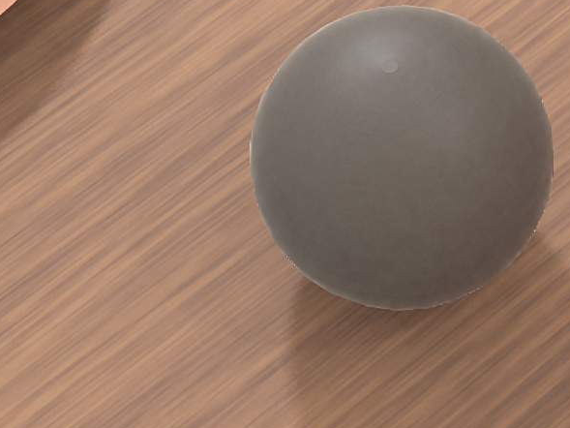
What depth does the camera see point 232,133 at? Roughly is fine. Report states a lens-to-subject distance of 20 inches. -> 20 inches.
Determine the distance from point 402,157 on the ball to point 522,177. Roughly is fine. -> About 1 inch.
